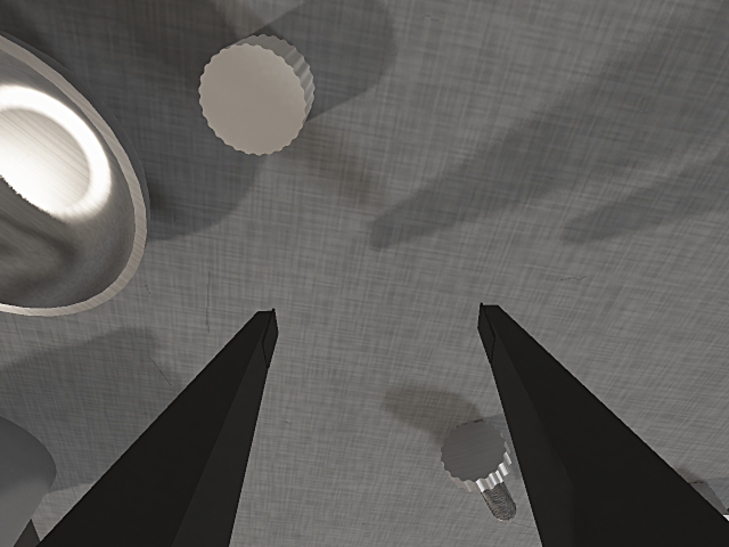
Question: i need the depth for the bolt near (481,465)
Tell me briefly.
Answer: Looks like 7.4 inches.

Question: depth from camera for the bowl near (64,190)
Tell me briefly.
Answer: That's 5.7 inches.

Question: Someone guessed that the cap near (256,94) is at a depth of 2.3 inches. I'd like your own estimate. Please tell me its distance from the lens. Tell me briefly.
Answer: Looks like 4.5 inches.

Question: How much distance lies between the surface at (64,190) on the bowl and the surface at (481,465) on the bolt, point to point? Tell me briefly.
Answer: Approximately 7.2 inches.

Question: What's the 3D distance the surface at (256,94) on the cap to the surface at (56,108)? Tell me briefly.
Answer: Close to 2.5 inches.

